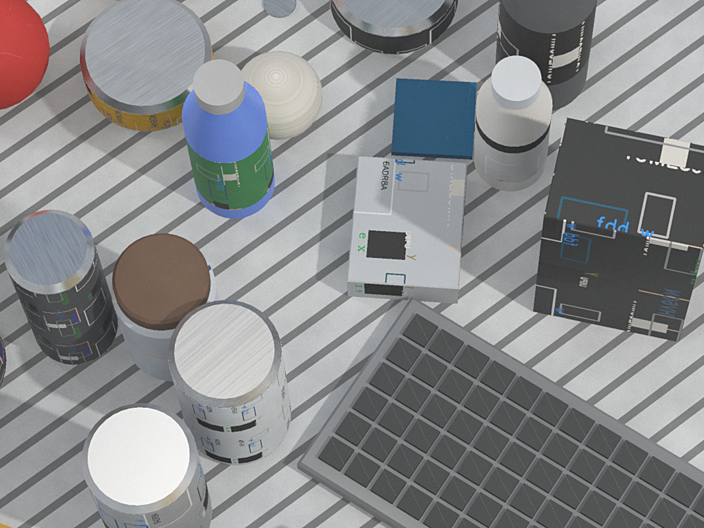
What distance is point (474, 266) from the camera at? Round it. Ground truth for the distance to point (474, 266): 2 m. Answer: 2 m
